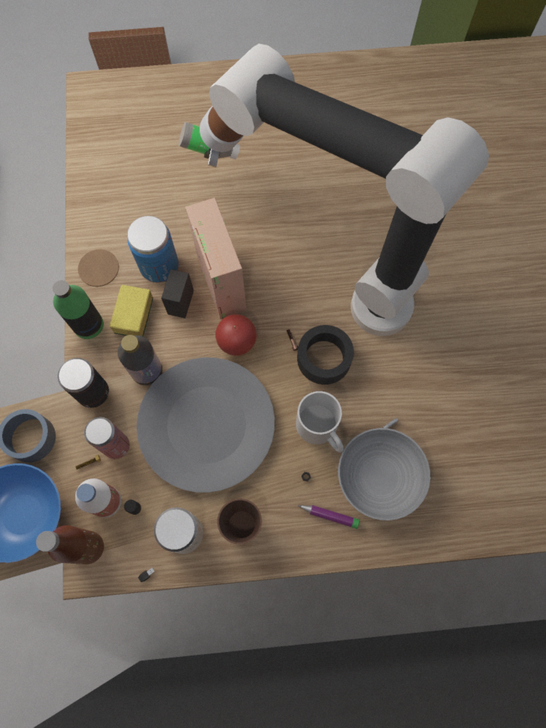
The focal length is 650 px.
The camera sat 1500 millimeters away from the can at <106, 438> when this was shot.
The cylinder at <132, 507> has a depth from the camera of 1570 millimeters.
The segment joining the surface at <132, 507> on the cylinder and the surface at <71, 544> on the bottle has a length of 210 millimeters.
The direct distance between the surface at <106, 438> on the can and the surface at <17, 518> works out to 348 millimeters.
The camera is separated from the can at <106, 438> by 1500 millimeters.
